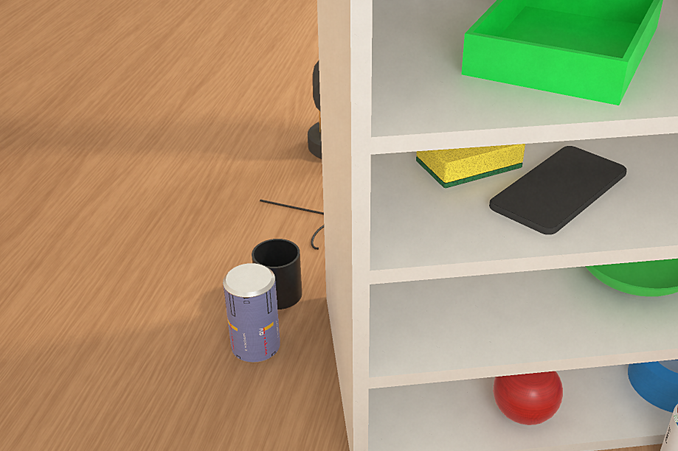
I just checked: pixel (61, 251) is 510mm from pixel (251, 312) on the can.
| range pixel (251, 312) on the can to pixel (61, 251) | 510mm |
